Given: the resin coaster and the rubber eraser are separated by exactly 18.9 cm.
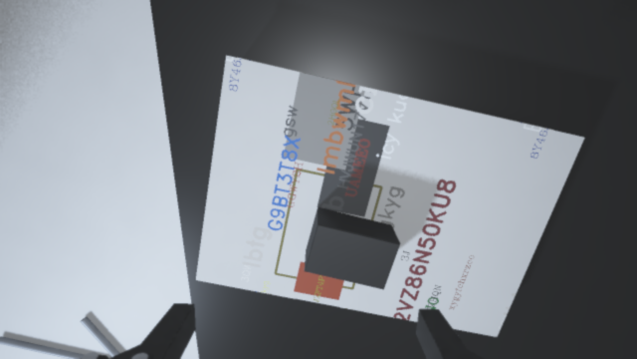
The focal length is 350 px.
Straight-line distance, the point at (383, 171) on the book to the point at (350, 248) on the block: 5.4 cm.
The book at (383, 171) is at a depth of 22.4 cm.
